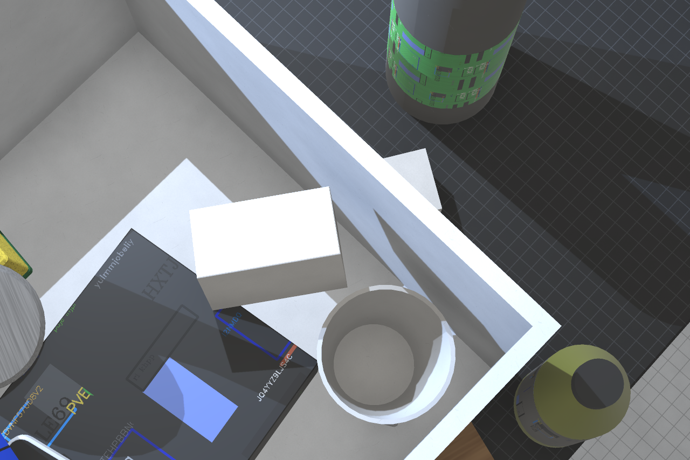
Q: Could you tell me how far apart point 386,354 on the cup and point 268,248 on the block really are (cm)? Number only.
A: 15.8
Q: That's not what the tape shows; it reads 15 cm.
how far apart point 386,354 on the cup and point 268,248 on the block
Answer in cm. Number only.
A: 15
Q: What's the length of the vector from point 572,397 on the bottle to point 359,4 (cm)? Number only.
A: 36
